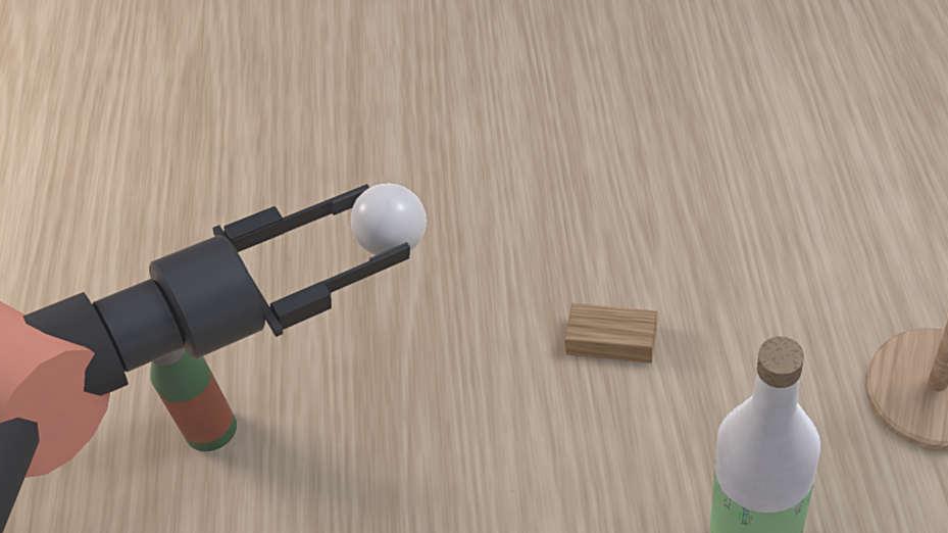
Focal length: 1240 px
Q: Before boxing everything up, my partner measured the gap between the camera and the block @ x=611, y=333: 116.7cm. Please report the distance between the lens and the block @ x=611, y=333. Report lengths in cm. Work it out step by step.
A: Distance = 116.7 cm (given)
There's nothing to calculate: the depth is 116.7 cm.
